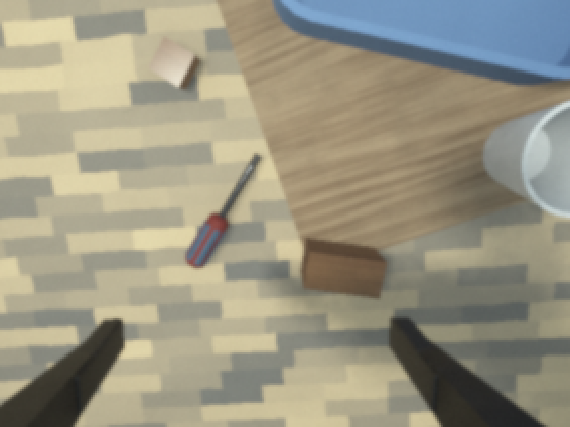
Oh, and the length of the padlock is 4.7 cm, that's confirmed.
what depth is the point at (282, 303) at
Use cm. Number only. 38
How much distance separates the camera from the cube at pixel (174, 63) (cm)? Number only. 31.4
